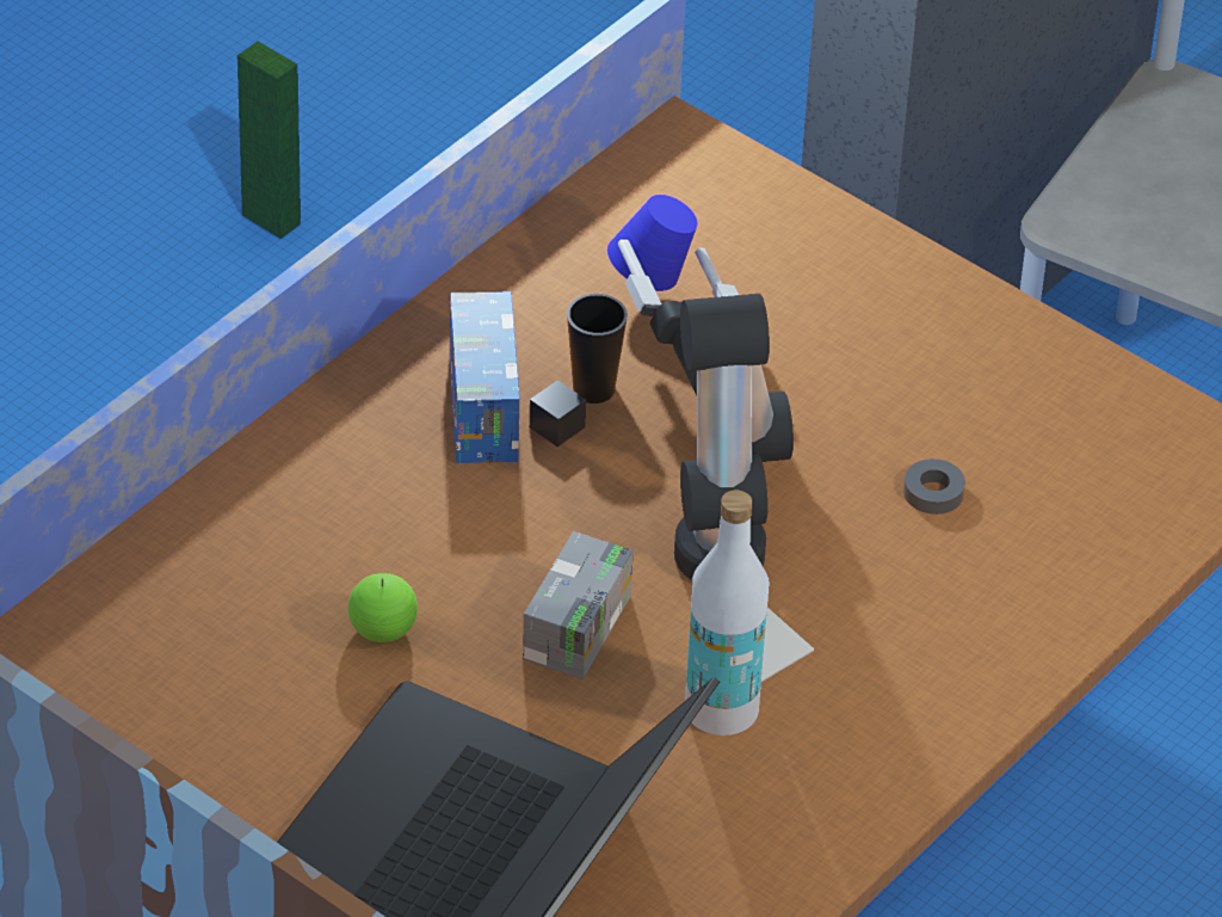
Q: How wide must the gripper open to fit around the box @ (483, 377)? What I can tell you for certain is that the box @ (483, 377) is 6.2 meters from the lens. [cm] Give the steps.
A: Depth = 620.0 cm, as given
Endpoints: (452, 379), (517, 375)
Size in the image = √((517 - 452)² + (379 - 375)²) = 65 px
Focal length ≈ 4730 px
Real size = depth × size in the image / focal length = 620.0 × 65 / 4730 = 8.5 cm
